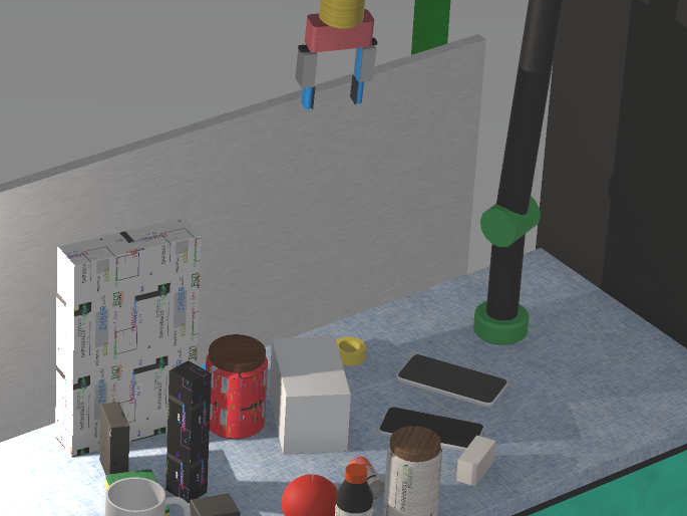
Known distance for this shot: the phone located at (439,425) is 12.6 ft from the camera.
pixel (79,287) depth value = 12 ft
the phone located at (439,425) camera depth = 12.6 ft
